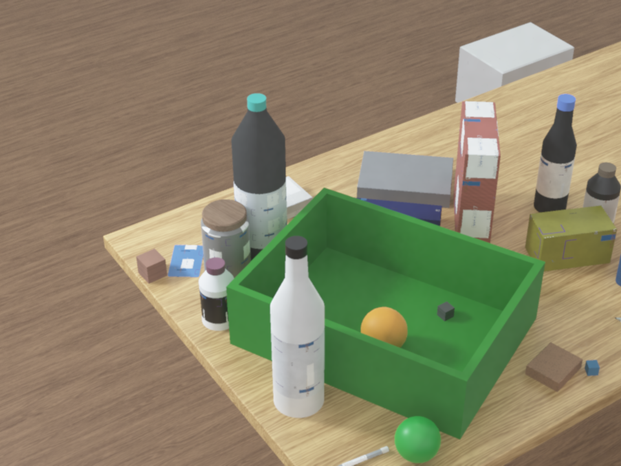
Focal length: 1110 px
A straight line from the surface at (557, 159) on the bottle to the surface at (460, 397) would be 0.58 m long.
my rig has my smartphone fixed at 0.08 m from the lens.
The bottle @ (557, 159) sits 1.96 m from the camera.
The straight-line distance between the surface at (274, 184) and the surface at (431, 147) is 0.5 m.
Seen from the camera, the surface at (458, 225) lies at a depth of 1.92 m.
